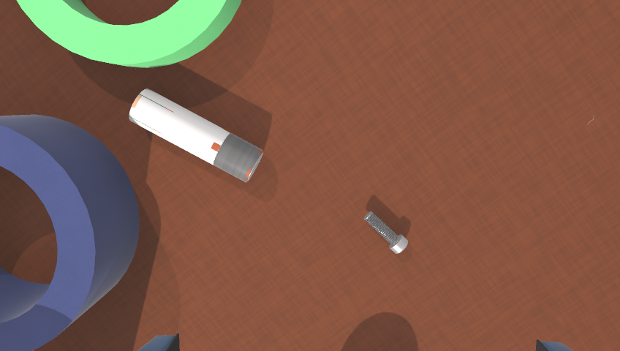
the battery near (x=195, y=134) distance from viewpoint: 225 millimetres
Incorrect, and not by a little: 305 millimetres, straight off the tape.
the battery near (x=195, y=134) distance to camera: 305 millimetres
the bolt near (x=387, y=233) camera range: 325 millimetres
